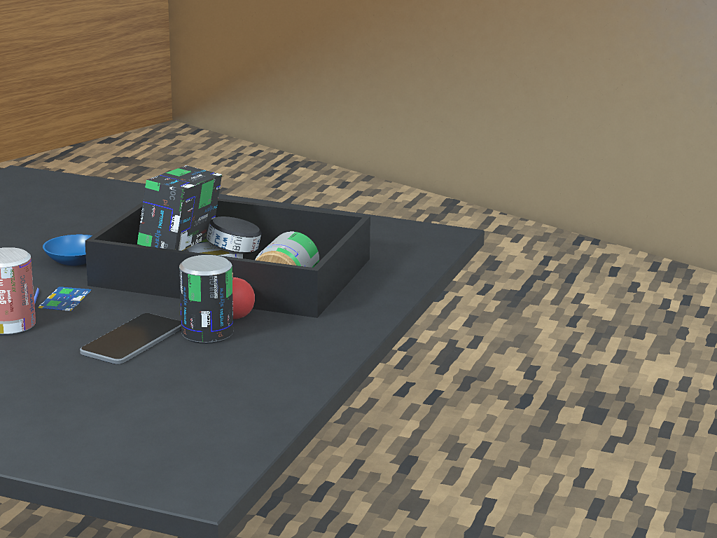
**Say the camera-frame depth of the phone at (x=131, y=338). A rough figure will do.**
2 meters

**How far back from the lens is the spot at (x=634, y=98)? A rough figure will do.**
4.3 meters

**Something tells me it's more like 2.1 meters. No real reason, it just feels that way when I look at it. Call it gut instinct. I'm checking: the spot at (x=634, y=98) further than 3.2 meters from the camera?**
Yes

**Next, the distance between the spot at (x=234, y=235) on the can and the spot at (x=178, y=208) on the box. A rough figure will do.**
0.1 meters

